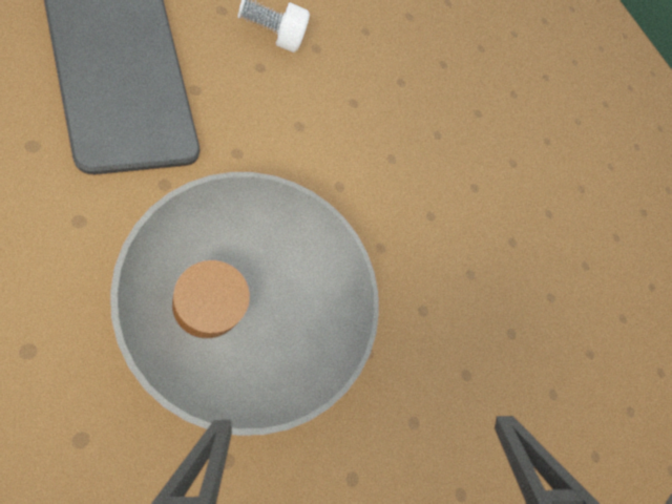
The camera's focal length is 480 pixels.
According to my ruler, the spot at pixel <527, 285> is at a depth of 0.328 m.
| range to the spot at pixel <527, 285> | 0.328 m. |
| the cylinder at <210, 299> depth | 0.225 m. |
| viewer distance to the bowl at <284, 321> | 0.256 m. |
